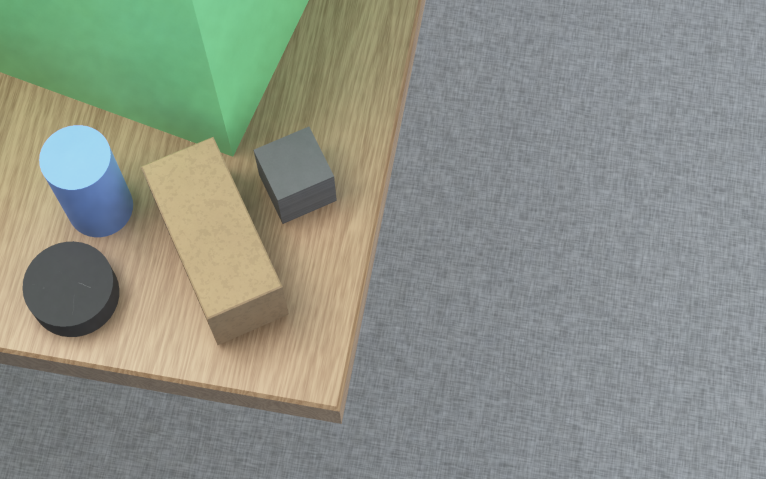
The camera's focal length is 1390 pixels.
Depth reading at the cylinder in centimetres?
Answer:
71.4 cm from the camera.
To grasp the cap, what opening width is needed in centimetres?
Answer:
It measures about 4.8 cm.
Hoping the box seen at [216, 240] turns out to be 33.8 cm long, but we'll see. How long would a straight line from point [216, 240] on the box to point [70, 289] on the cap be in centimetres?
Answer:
~8.6 cm
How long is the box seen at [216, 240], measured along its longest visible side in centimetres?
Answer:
That's around 10.3 cm.
